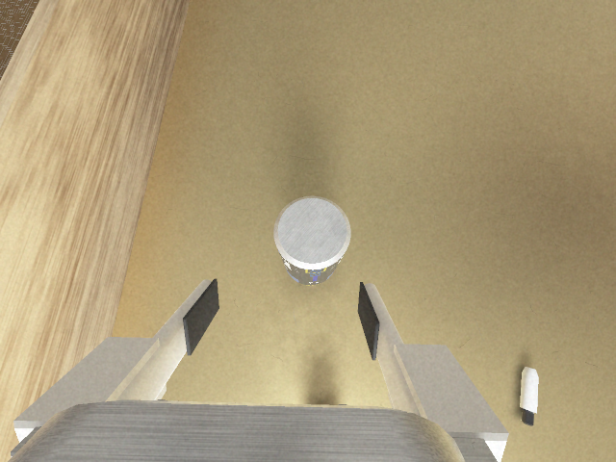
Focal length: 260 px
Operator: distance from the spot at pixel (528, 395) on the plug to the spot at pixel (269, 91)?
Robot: 51.4 centimetres
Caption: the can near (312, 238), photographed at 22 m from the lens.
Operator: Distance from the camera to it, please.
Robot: About 22 centimetres, going by the photo. Is 22 m a typo?
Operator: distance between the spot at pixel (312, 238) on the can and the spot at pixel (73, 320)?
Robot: 30.2 centimetres
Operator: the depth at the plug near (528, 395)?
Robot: 28.1 centimetres
